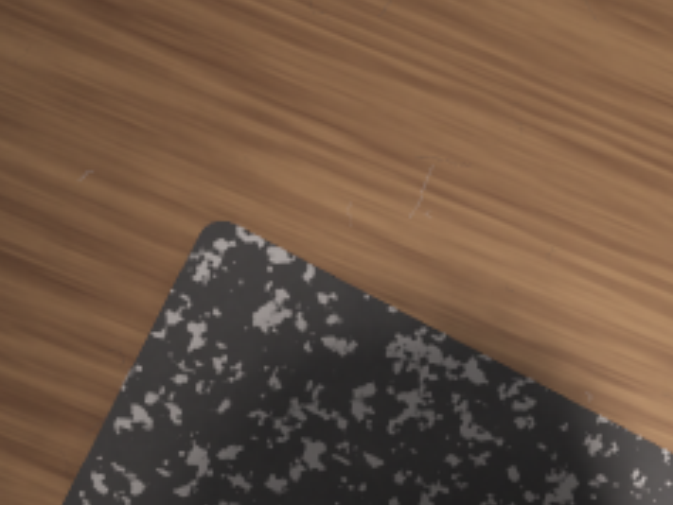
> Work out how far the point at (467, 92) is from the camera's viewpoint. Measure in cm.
29
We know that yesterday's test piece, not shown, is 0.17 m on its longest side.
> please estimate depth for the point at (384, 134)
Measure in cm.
29
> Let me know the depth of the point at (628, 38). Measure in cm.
28.8
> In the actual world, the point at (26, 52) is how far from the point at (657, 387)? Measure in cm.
29.3
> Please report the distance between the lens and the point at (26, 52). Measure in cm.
29.3
